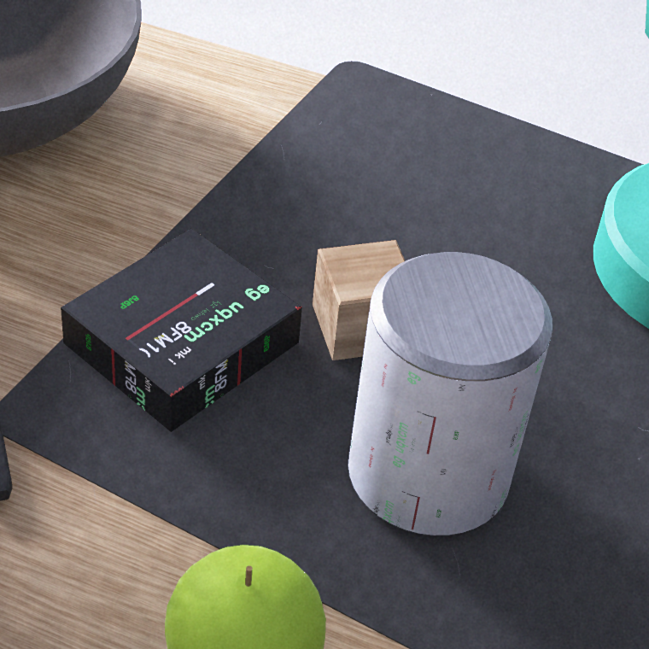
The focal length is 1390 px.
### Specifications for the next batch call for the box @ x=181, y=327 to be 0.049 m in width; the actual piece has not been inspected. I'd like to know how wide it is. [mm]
92

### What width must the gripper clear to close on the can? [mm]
72

